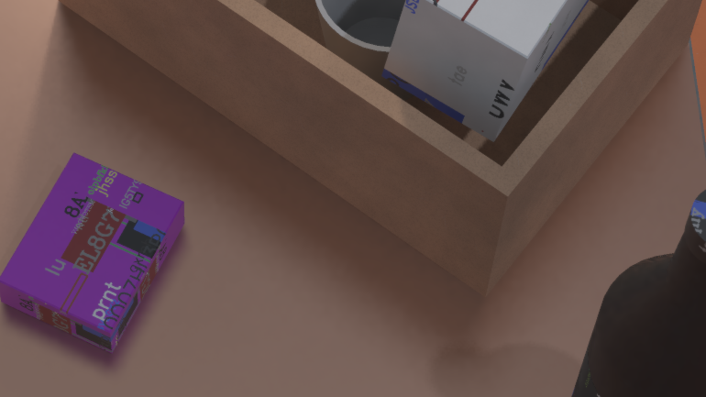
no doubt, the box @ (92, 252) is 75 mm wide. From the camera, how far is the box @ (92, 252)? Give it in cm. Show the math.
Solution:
Real span ~ 7.5 cm, as given
Endpoints: (34, 219), (150, 283)
Apparent span = sqrt((150 - 34)**2 + (283 - 219)**2) = 132 px
Focal length ~ 2480 px
Depth = focal length * real span / apparent span = 2480 * 7.5 / 132 = 140.9 cm
